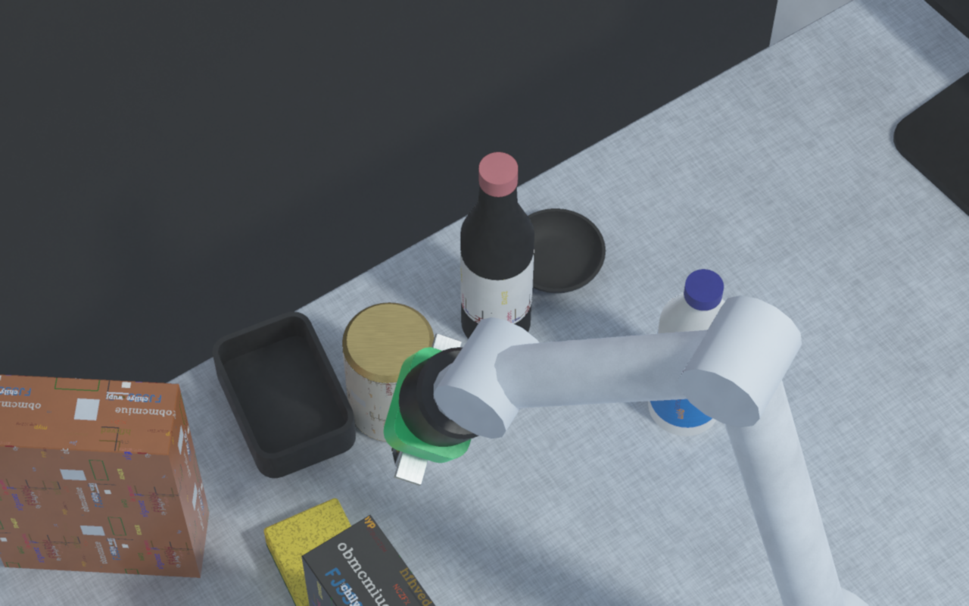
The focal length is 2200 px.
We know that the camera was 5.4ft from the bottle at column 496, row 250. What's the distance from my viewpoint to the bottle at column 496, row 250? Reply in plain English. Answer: It's 5.4ft away.
